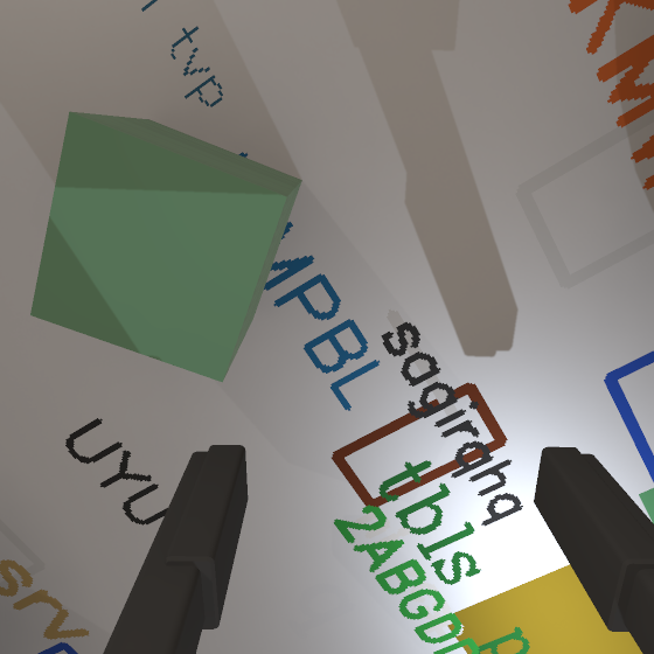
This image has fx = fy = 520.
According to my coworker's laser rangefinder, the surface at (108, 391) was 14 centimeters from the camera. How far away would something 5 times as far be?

70 centimeters

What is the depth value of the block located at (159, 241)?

8.8 centimeters

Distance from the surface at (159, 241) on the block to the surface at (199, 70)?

4.8 centimeters

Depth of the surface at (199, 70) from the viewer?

11.2 centimeters

